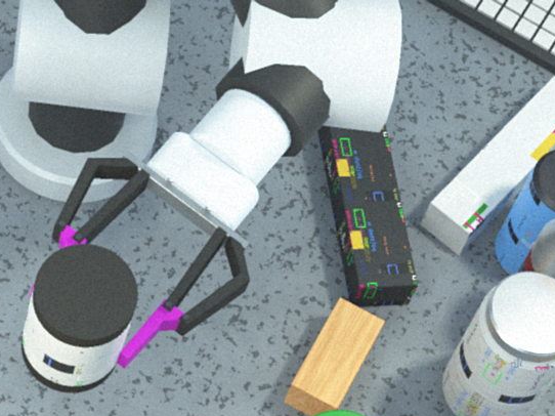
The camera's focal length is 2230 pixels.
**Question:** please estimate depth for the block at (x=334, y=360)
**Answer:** 5.9 ft.

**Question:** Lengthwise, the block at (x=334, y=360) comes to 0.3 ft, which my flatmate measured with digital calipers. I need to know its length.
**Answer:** 0.3 ft.

